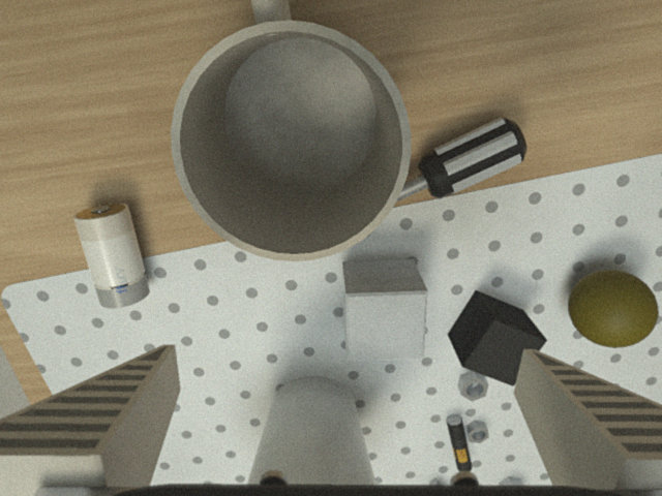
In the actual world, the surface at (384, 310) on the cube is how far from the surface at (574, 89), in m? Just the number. 0.146
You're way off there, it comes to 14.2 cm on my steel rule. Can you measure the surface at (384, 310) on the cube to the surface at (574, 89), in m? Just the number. 0.142
